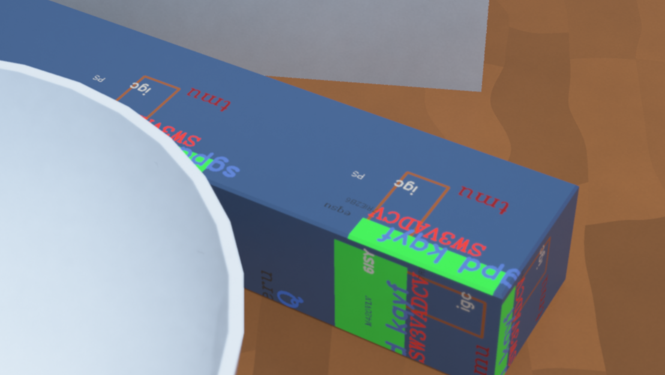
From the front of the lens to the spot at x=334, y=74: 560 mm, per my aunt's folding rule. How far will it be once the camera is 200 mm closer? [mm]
360 mm.
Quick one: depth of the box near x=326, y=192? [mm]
440 mm.
